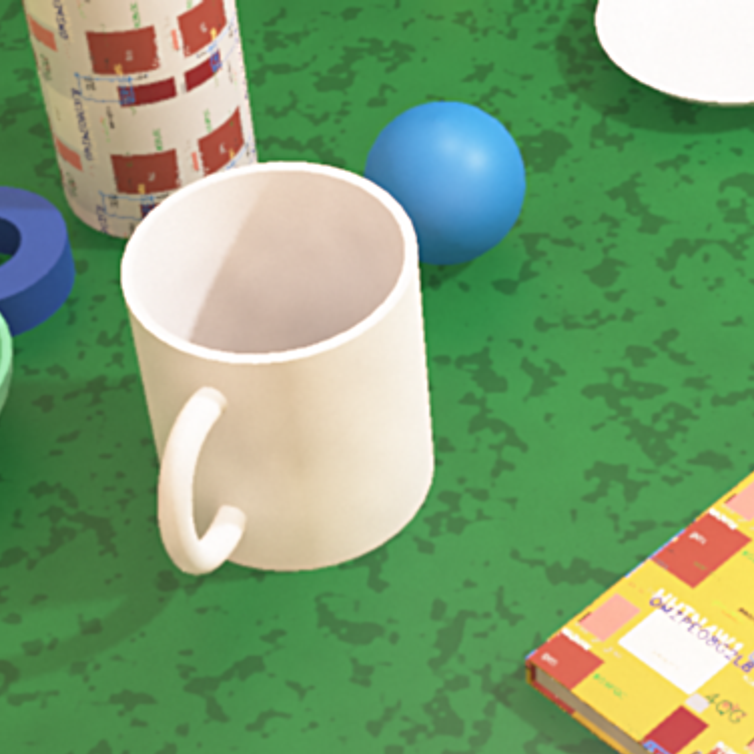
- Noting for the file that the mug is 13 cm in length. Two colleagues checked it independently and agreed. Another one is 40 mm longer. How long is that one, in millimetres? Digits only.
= 170
